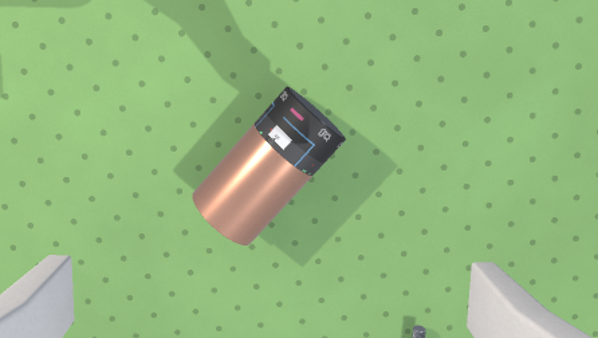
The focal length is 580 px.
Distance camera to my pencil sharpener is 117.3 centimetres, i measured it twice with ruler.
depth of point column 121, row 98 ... 25.1 centimetres
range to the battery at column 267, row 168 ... 22.8 centimetres
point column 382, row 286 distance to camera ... 27.9 centimetres
